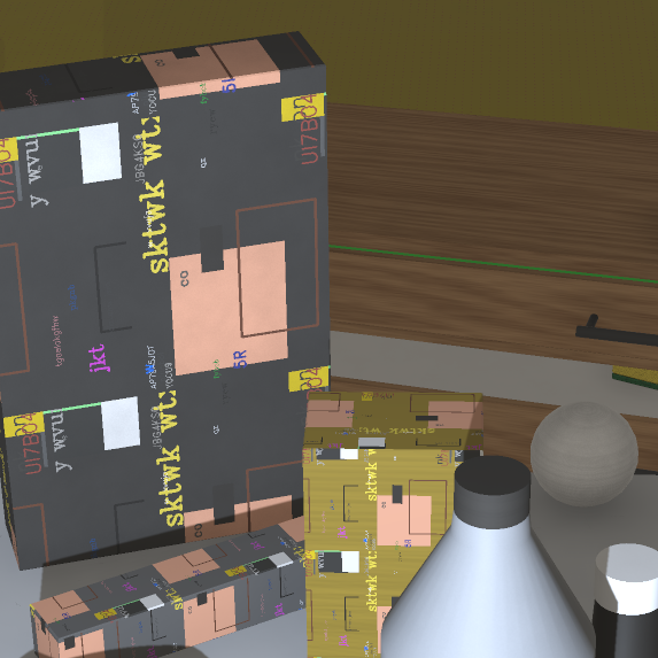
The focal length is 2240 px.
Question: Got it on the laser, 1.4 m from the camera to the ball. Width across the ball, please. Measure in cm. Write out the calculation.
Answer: Depth = 140.0 cm, as given
Opposite edges: (534, 437), (635, 471)
Size in the image = √((635 − 534)² + (471 − 437)²) = 107 px
True size = depth × size in the image ÷ focal length = 140.0 × 107 ÷ 2240 = 6.7 cm
